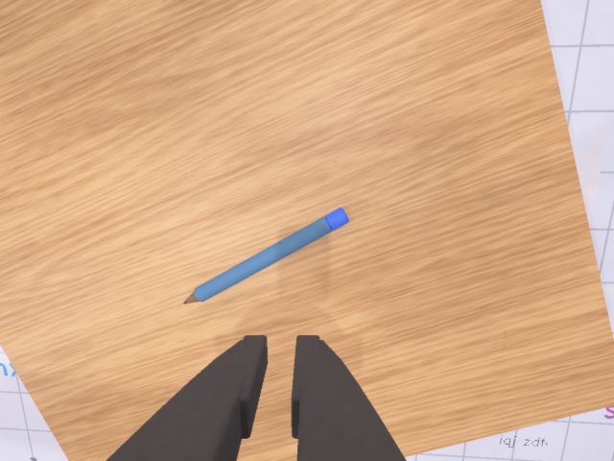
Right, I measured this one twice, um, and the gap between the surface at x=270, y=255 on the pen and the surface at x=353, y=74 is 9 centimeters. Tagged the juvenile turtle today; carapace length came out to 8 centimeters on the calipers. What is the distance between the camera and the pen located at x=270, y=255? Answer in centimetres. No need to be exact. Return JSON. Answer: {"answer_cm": 12}
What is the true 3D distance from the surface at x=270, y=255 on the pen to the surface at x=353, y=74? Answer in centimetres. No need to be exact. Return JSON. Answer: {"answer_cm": 9}
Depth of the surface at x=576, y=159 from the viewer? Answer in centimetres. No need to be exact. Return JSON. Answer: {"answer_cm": 12}
